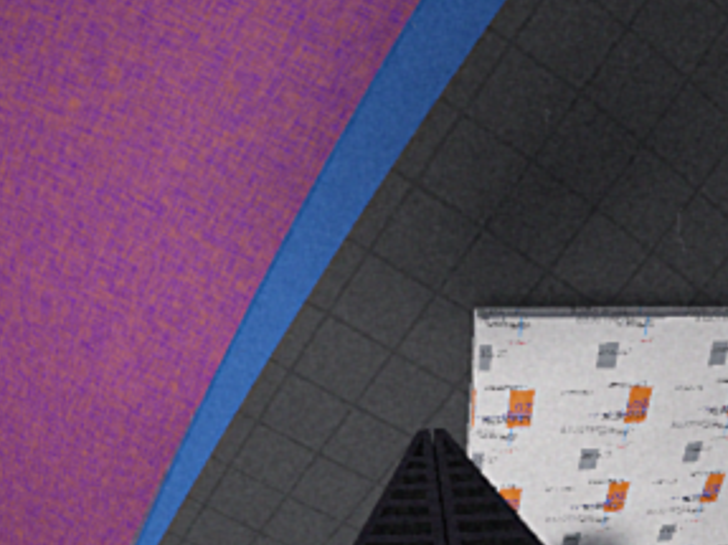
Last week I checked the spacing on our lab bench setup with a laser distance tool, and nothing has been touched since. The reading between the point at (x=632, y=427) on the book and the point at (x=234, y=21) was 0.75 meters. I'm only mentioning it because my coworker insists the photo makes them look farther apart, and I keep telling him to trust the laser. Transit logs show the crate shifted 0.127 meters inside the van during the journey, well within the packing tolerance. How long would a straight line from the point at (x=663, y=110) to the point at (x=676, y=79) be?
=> approx. 0.013 meters
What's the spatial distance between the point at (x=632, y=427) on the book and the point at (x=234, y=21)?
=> 0.75 meters
